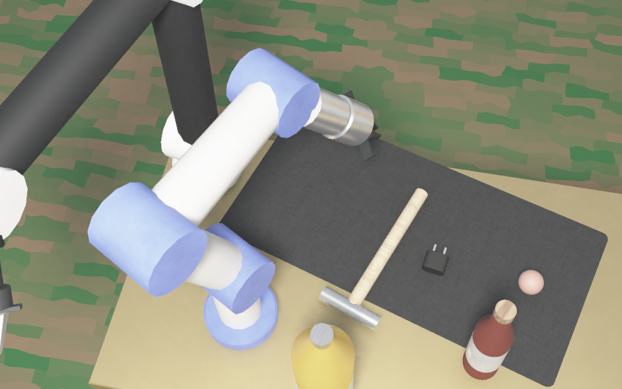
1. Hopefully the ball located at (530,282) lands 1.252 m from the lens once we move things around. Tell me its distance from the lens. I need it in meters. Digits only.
1.322
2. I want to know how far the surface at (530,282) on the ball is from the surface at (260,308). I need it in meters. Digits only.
0.462
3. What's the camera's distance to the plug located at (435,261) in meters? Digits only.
1.367
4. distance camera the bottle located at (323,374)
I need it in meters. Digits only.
1.04
